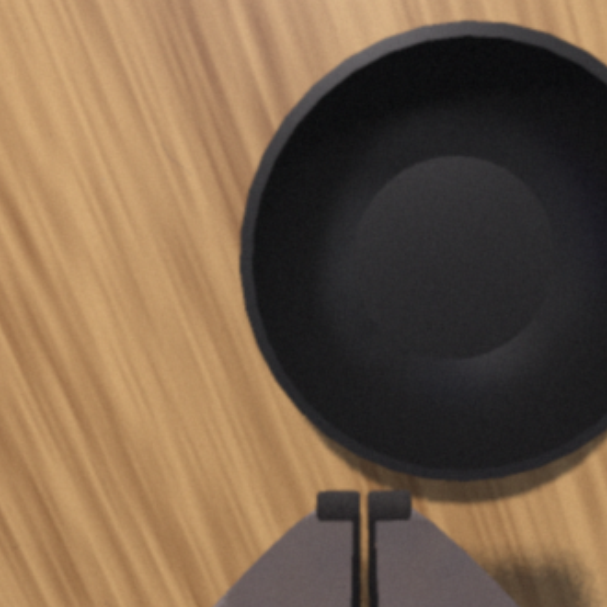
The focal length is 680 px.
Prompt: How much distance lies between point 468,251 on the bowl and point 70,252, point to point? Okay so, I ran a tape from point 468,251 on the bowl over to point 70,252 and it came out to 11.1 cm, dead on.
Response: 11.1 cm

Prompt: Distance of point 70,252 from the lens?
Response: approximately 20.1 cm

